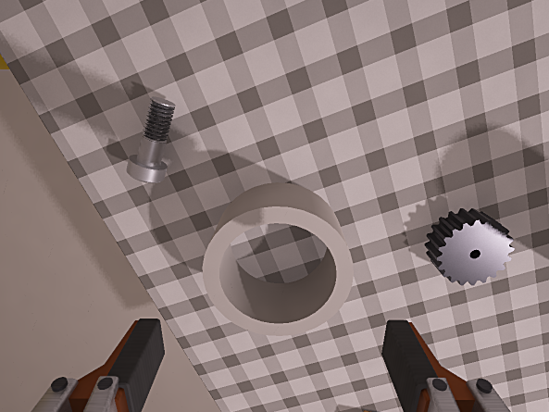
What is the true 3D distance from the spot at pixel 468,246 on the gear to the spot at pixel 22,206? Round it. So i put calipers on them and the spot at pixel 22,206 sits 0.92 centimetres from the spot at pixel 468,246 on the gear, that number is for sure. 0.92 centimetres can't be right. It looks like about 133 centimetres.
